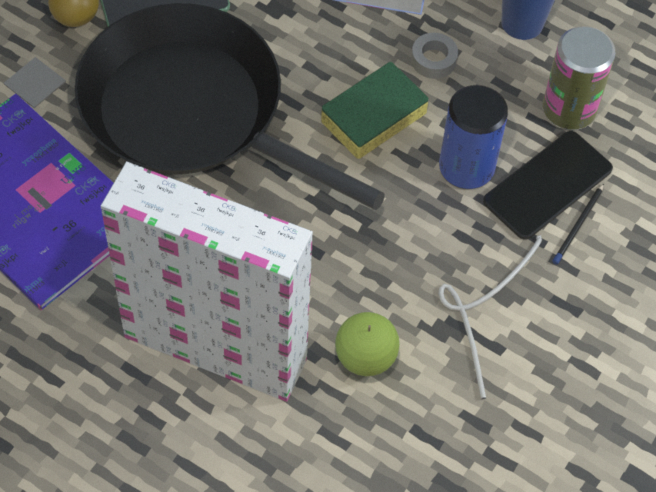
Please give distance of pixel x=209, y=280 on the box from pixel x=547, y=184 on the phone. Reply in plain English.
Around 0.49 m, point to point.
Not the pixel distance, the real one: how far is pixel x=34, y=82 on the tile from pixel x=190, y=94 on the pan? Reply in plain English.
The distance is about 0.19 m.
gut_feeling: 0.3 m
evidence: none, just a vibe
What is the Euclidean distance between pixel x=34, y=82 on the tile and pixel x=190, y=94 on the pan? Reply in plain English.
It's about 0.19 m.
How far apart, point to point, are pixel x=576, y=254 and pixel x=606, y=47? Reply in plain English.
It comes to 0.24 m.
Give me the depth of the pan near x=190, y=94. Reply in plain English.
1.86 m, roughly.
